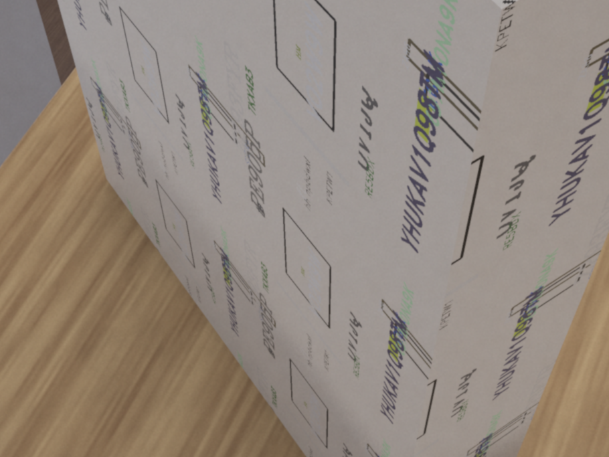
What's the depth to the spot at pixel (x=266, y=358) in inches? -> 15.1 inches.
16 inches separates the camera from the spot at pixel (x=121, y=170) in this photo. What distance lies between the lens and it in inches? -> 16 inches.
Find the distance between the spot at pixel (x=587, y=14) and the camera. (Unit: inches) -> 6.1 inches.
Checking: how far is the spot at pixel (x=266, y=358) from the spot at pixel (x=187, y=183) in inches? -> 2.6 inches.
